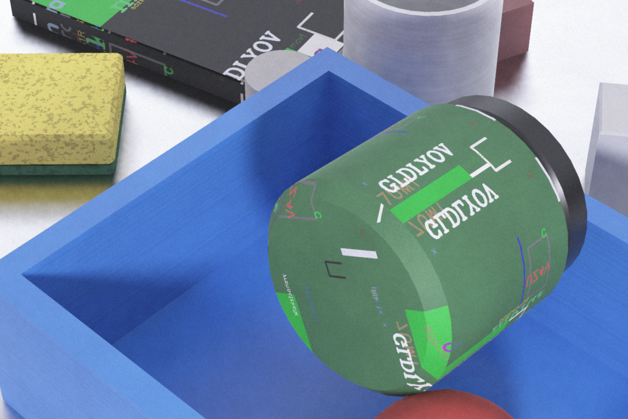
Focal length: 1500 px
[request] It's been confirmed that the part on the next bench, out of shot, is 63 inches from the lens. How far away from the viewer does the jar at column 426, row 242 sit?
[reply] 20 inches
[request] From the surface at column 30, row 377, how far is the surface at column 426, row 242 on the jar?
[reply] 7 inches
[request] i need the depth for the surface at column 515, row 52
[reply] 32 inches
